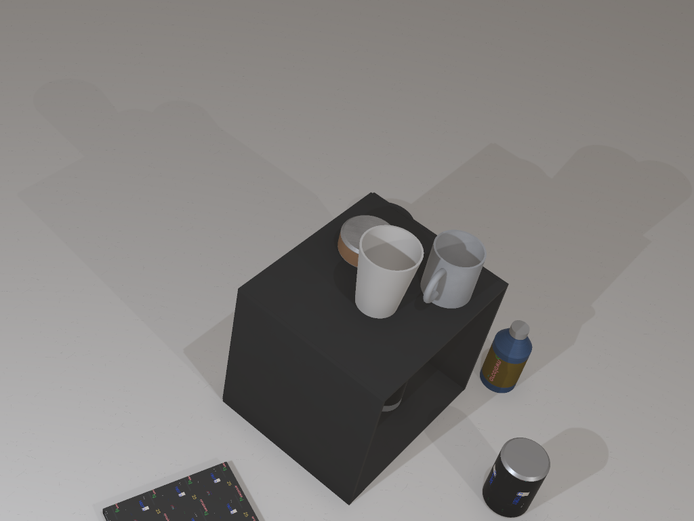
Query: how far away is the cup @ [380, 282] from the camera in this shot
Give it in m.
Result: 1.38
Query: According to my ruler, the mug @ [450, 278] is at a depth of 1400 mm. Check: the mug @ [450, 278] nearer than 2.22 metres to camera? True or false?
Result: True
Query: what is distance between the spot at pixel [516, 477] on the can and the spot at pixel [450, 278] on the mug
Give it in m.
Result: 0.3
